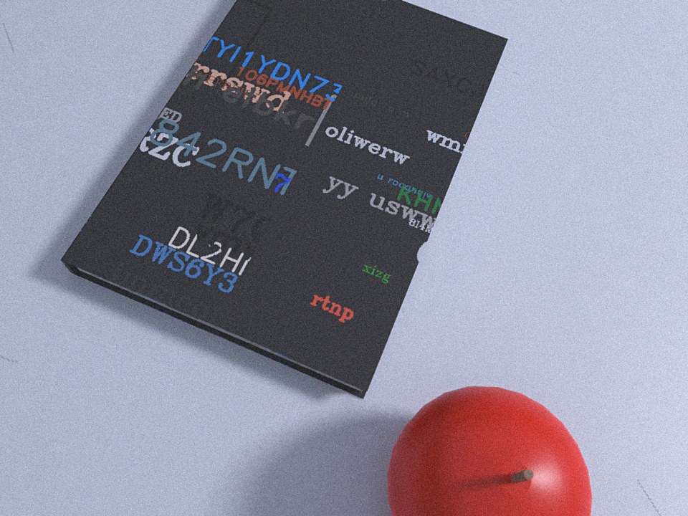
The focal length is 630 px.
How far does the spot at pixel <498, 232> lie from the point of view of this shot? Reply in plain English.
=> Roughly 25.9 cm from the viewpoint.
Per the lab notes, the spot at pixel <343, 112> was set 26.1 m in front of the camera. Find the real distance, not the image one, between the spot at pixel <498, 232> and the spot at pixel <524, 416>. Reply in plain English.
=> They're about 9.9 cm apart.
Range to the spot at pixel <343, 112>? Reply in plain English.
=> Roughly 26.1 cm. The 26.1 m figure must have the wrong number or unit.
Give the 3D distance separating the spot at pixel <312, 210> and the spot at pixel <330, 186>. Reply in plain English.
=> About 1.3 cm.
